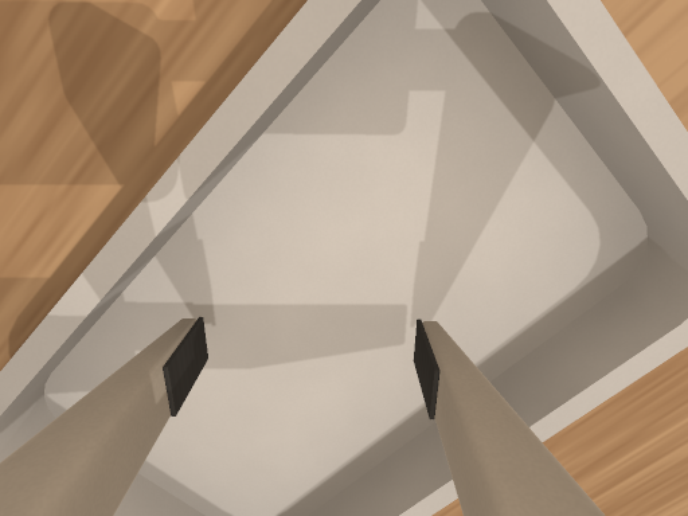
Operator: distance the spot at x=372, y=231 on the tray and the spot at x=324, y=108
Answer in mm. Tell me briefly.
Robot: Just about 38 millimetres.
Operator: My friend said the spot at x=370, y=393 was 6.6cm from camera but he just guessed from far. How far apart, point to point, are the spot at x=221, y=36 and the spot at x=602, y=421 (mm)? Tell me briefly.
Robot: ~185 millimetres
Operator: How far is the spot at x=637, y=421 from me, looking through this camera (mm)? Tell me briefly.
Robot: Estimated at 148 millimetres.
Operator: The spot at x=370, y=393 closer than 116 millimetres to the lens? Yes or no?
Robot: No
